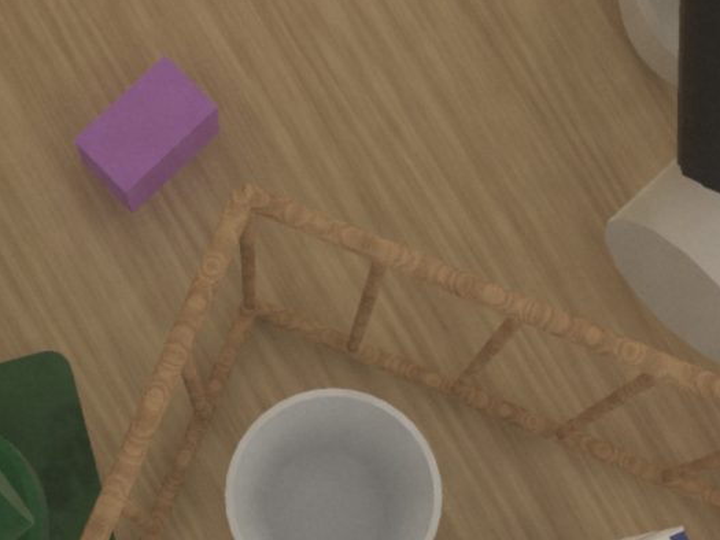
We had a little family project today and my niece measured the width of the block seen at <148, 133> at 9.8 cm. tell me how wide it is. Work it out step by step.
Real span ≈ 9.8 cm, as given
Answer: 9.8 cm
